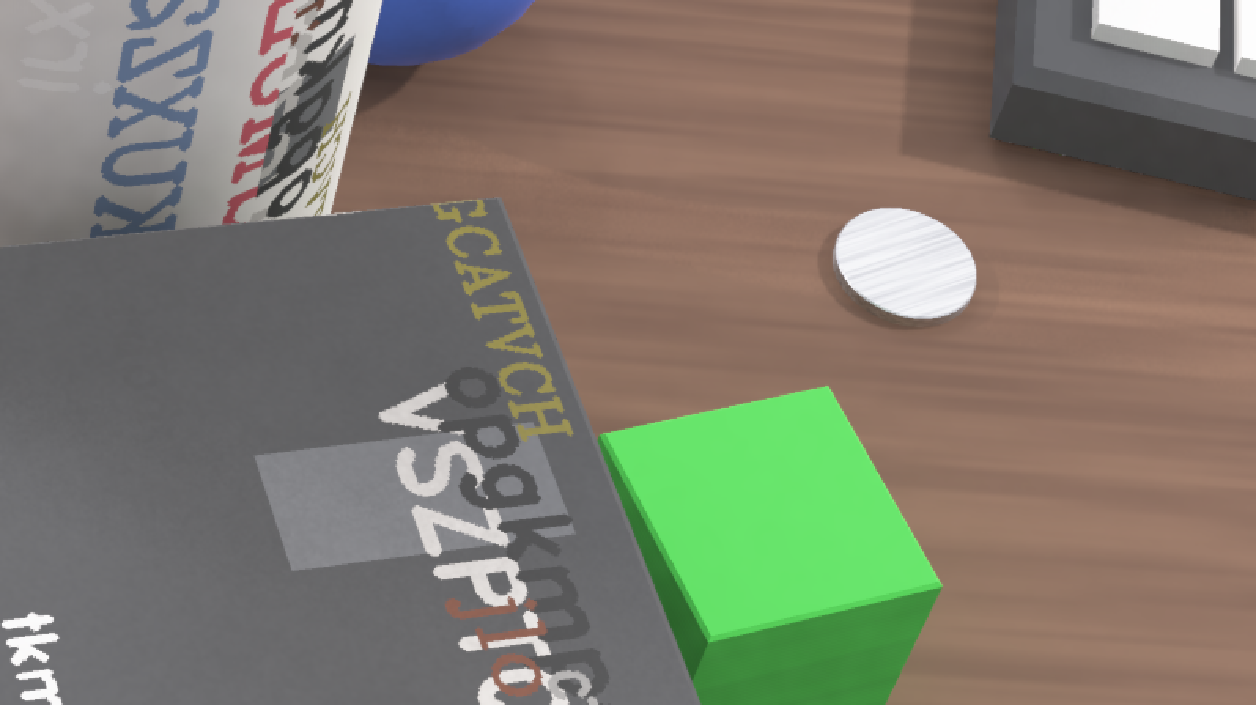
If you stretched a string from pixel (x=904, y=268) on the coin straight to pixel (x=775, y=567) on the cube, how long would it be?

~8 cm

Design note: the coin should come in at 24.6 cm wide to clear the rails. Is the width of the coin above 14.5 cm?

no

